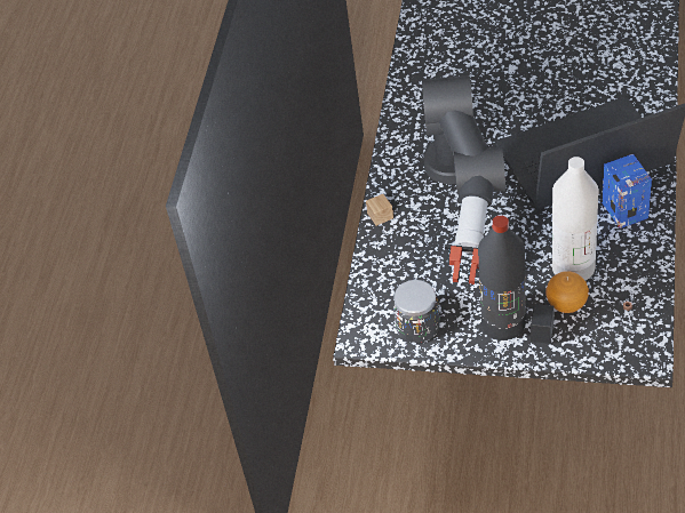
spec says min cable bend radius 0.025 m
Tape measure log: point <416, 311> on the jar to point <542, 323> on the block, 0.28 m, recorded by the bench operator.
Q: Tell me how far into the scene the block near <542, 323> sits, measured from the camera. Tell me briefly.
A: The camera is 3.26 m from the block near <542, 323>.
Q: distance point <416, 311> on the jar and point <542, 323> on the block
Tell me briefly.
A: The answer is 0.28 m.
